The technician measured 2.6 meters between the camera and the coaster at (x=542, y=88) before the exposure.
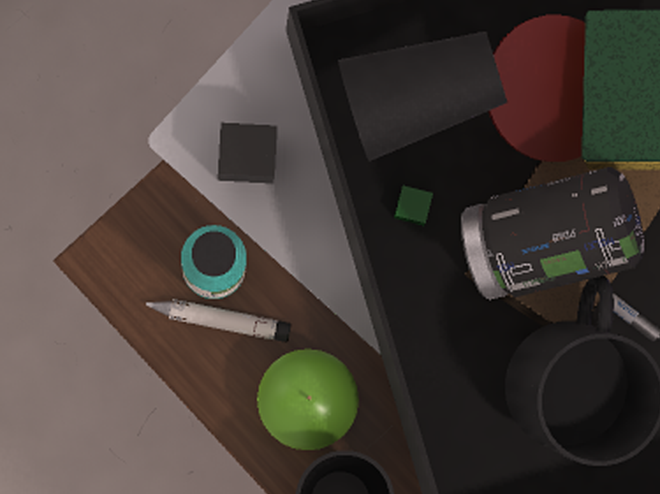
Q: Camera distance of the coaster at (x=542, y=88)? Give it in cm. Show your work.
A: Depth ≈ 260.0 cm (your figure)
So the depth is 260.0 cm.
